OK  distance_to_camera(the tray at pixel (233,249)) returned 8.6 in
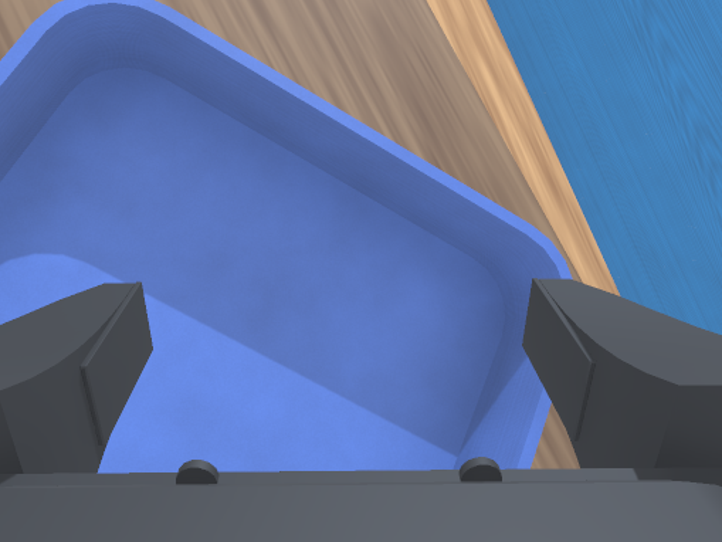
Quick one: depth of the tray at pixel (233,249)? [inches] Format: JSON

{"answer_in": 8.6}

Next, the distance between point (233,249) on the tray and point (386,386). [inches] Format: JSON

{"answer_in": 3.2}

